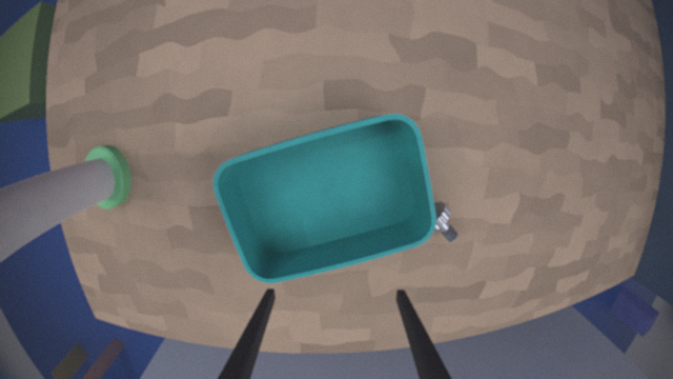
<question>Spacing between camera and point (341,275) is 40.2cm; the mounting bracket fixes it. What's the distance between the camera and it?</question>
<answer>40.2cm</answer>
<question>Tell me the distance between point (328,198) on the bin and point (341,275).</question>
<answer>12.5cm</answer>
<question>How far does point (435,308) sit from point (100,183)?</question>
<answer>58.5cm</answer>
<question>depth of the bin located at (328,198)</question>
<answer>36.8cm</answer>
